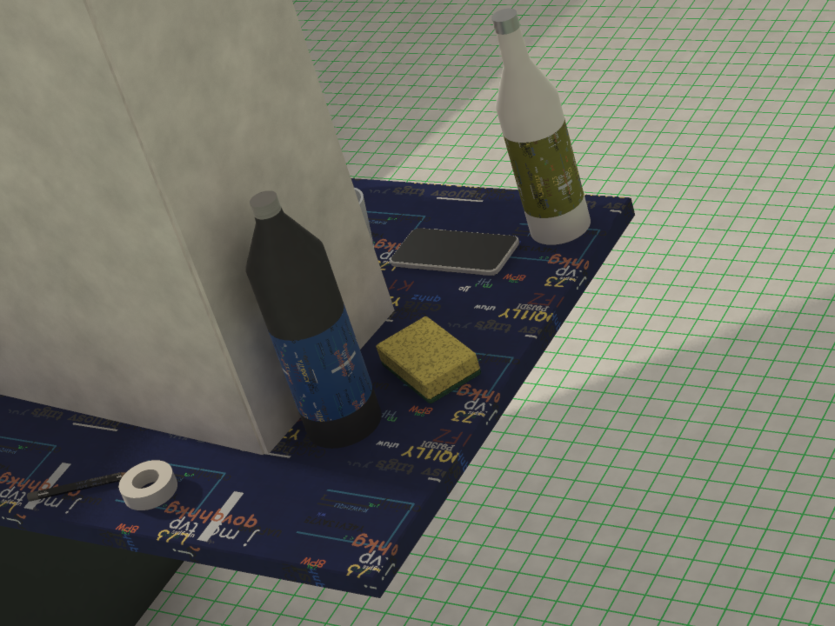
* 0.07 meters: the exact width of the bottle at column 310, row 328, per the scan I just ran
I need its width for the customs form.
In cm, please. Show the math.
Physical size ≈ 7.0 cm, as given
No estimate is needed, so the answer is 7.0 cm.
